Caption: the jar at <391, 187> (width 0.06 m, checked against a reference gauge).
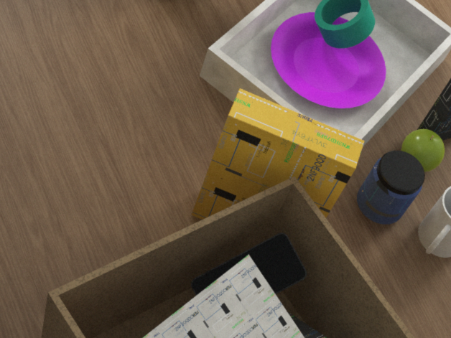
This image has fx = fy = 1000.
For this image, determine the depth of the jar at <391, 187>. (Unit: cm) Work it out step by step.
True size ≈ 6.0 cm, as given
Opposite edges: (369, 173), (412, 201)
Size in pixels = √((412 − 369)² + (201 − 173)²) = 51 px
Depth = focal length × true size ÷ size in pixels = 1000 × 6.0 ÷ 51 = 117.6 cm
